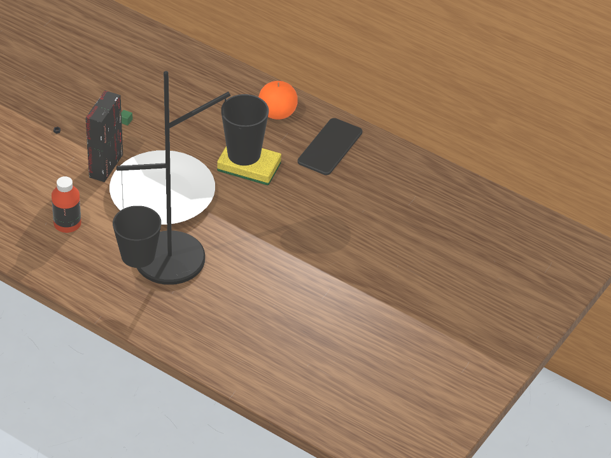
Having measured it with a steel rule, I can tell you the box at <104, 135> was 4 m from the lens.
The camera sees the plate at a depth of 4.1 m.
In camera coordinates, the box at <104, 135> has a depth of 4 m.
